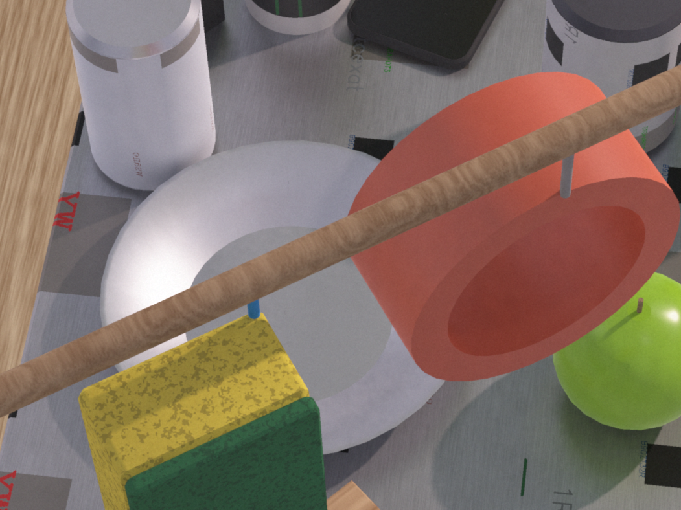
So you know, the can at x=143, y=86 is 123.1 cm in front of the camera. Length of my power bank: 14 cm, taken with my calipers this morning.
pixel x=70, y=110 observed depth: 245.1 cm
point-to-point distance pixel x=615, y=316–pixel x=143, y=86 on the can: 25.7 cm
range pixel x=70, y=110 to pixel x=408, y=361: 126.2 cm
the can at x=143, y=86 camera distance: 123.1 cm
